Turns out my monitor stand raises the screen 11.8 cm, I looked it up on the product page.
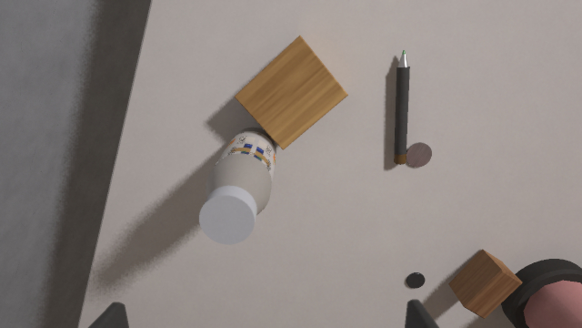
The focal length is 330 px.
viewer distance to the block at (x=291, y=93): 25.9 cm
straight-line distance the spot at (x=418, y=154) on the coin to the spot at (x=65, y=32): 41.6 cm
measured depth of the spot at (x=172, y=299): 36 cm
